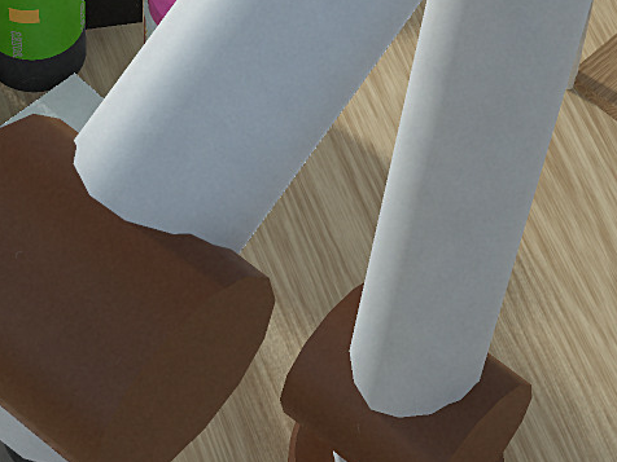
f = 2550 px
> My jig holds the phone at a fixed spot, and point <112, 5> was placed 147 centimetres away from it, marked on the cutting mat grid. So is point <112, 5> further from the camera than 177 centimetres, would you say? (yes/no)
No.
